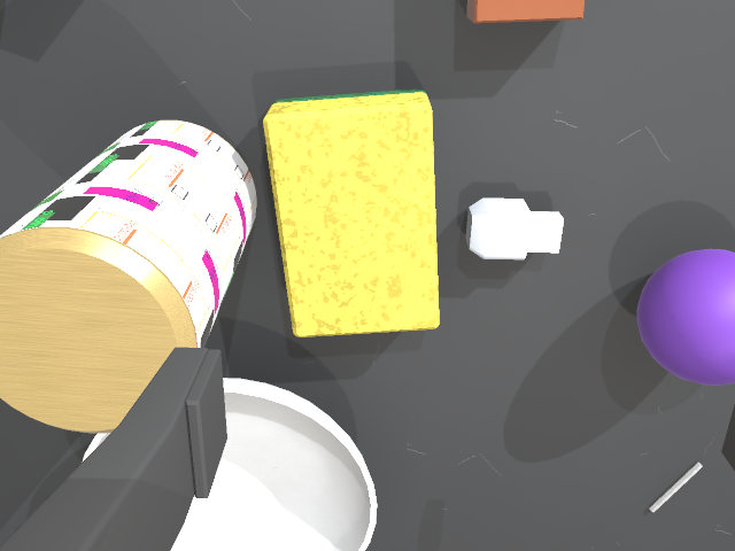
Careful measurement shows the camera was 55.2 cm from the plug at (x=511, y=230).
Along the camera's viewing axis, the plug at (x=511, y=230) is 55.2 cm out.
